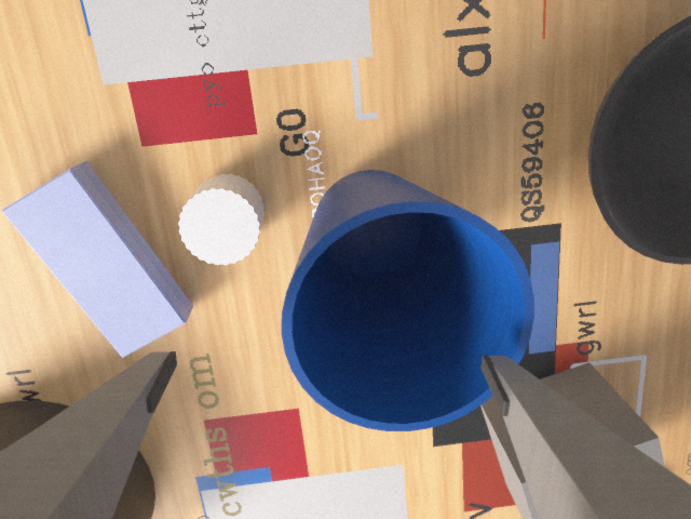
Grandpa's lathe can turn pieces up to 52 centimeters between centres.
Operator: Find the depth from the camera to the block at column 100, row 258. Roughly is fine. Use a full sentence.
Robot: The distance between the lens and the block at column 100, row 258 is 23 centimeters.
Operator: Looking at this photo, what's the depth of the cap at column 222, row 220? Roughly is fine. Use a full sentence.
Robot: The cap at column 222, row 220 sits 22 centimeters from the camera.
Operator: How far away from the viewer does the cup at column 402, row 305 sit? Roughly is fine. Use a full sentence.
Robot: Relative to the camera, the cup at column 402, row 305 sits at a depth of 23 centimeters.
